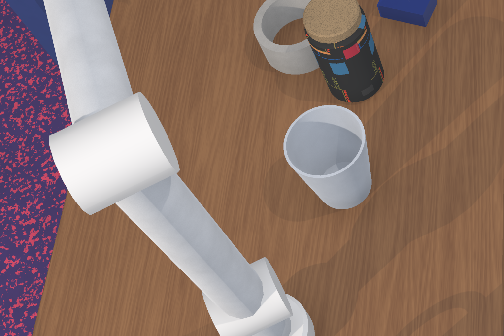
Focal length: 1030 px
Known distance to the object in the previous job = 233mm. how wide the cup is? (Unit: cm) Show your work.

Distance from the camera ≈ 111.8 cm
Opposite edges: (300, 115), (369, 190)
Size in the image = √((369 − 300)² + (190 − 115)²) = 102 px
Real size = distance from the camera × size in the image ÷ focal length = 111.8 × 102 ÷ 1030 = 11.1 cm
